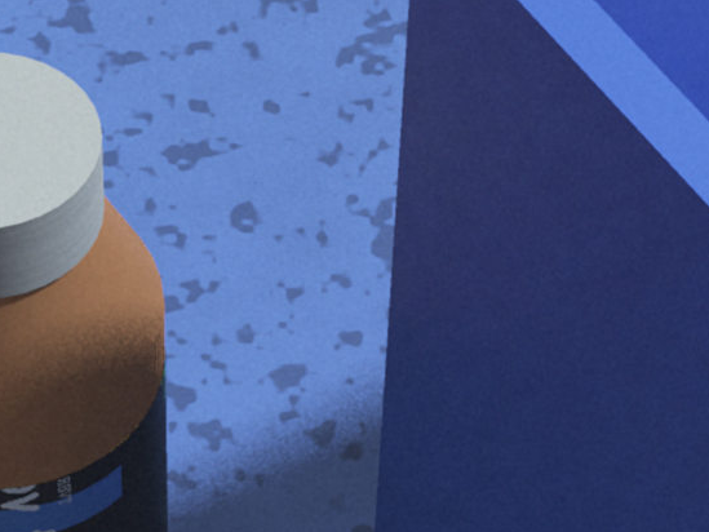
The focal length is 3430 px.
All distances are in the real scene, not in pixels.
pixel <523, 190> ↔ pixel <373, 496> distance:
6.3 inches
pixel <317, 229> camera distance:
21.8 inches
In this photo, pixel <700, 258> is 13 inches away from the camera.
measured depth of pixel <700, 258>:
13 inches
